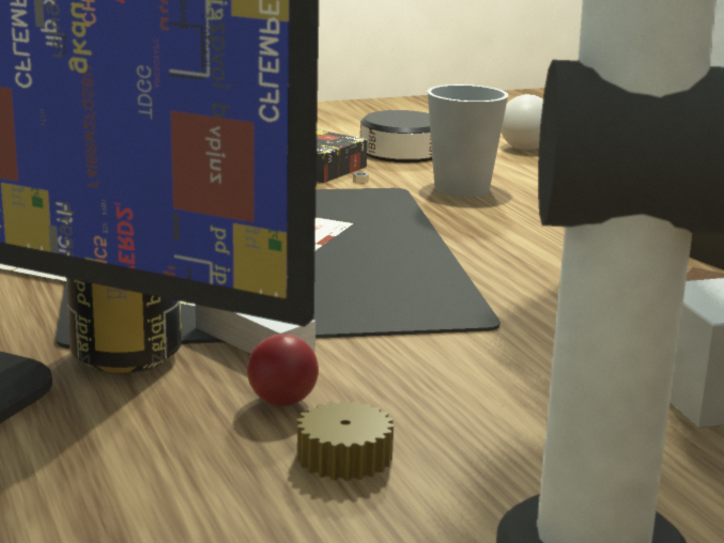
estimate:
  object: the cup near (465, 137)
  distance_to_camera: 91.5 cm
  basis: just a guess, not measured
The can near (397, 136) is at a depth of 114.4 cm.
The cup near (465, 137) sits 103 cm from the camera.
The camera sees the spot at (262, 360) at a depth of 64.7 cm.
